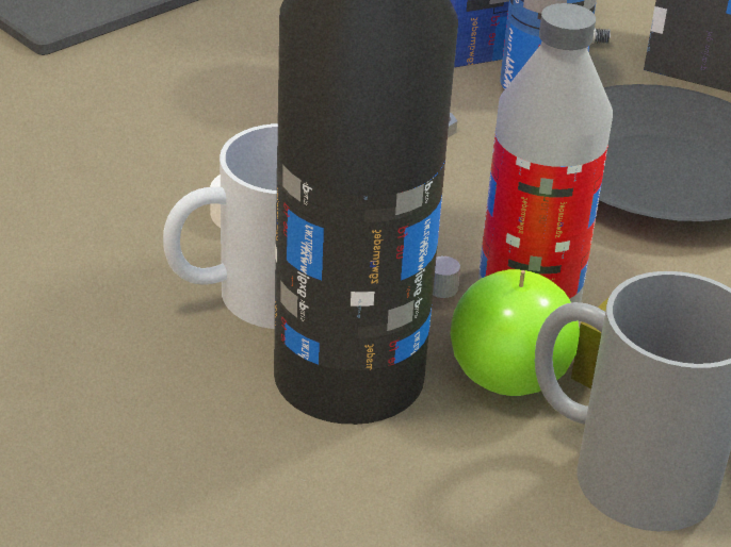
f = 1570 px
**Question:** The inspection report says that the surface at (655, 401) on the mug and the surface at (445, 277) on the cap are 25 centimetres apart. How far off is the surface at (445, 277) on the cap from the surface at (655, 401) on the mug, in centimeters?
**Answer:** 25

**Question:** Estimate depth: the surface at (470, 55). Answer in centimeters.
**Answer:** 135.1

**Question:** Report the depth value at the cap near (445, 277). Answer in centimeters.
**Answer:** 108.4

